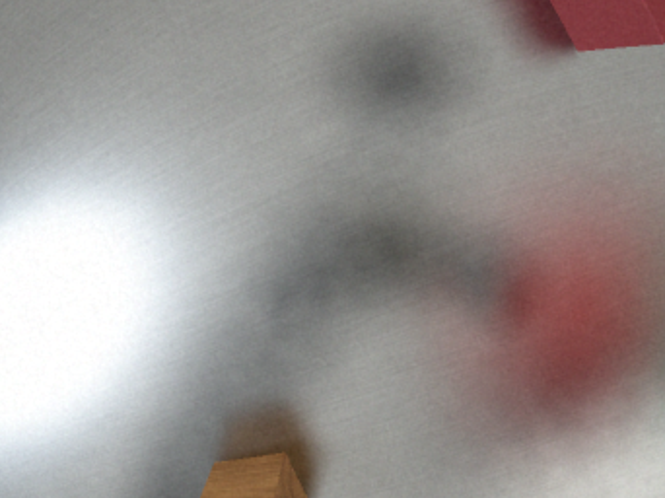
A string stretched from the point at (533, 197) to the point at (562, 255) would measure 0.02 m.
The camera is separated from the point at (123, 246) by 0.156 m.
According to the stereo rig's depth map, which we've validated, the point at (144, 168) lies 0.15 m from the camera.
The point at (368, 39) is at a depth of 0.131 m.
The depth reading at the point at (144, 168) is 0.15 m.
